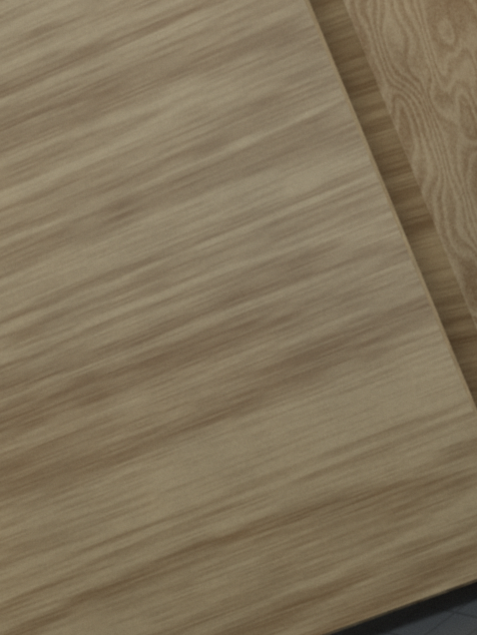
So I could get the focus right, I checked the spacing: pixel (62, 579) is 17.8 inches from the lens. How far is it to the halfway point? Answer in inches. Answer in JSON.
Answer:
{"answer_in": 8.9}
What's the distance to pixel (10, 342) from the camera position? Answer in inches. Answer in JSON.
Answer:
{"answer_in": 17.1}
